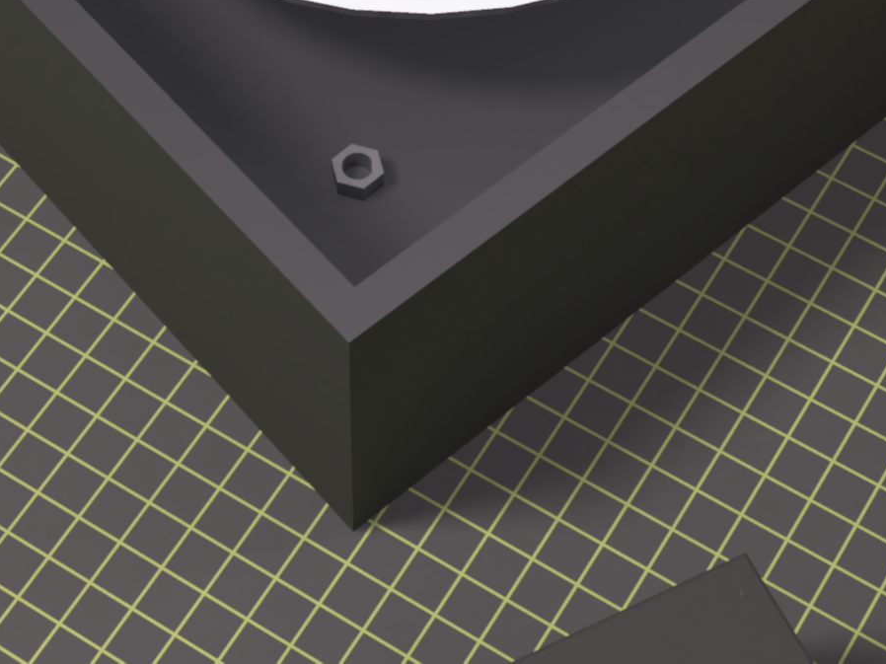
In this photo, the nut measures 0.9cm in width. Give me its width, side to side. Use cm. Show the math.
True size = 0.9 cm (given)
Answer: 0.9 cm
